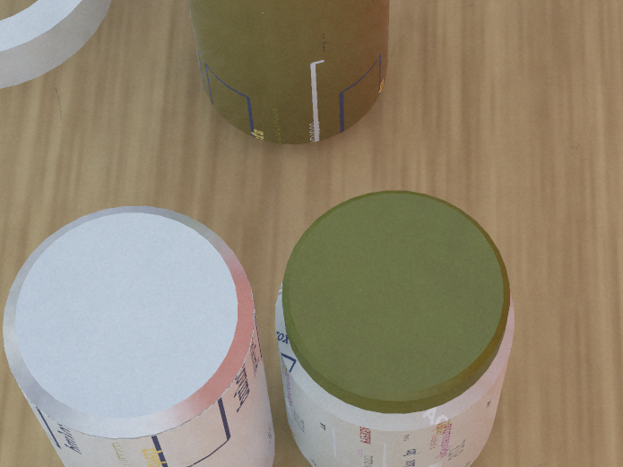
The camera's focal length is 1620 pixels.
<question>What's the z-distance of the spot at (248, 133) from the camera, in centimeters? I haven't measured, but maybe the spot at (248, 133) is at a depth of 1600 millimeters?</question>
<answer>Maybe 57.8 cm.</answer>
